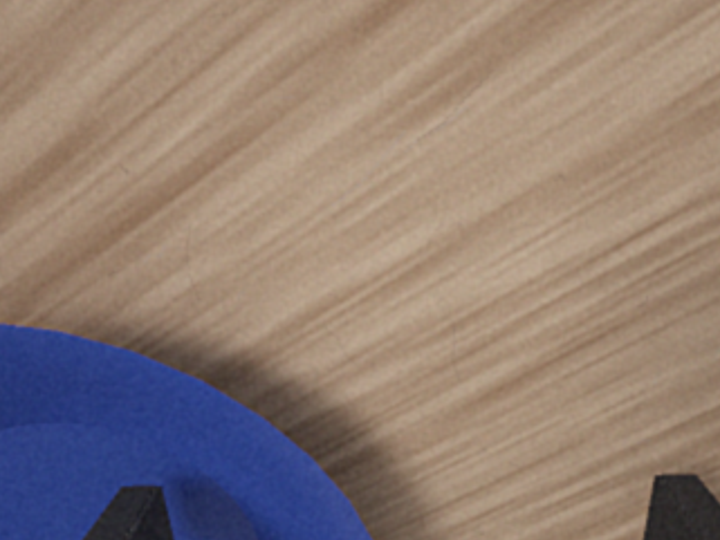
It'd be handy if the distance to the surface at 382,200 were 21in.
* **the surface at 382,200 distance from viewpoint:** 3.9in
